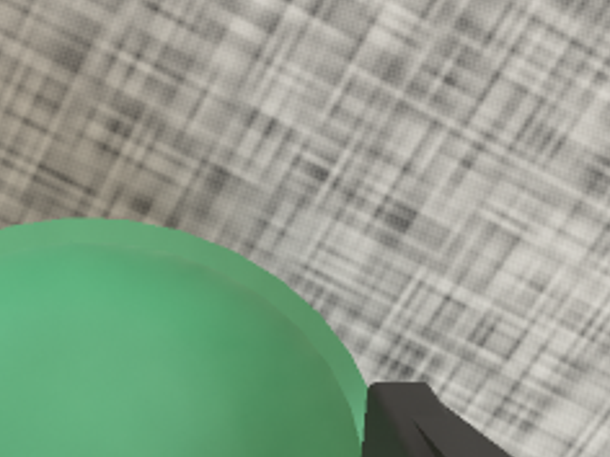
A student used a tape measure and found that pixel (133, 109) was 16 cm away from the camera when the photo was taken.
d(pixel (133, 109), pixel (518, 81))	5.9 cm.
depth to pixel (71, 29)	15.5 cm.
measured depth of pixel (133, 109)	16 cm.
